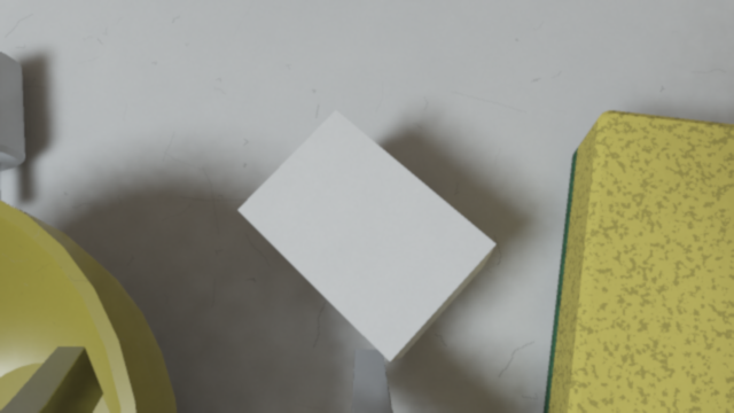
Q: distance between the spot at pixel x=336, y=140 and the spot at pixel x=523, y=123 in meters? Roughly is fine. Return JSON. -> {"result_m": 0.07}
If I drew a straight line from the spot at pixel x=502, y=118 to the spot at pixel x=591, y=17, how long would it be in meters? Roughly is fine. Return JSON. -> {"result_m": 0.05}
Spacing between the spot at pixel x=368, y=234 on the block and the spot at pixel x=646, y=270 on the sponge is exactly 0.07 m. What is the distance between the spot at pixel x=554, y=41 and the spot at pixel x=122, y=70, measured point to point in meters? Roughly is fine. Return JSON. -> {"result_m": 0.17}
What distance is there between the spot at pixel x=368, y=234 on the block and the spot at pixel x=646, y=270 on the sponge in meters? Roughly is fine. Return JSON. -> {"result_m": 0.07}
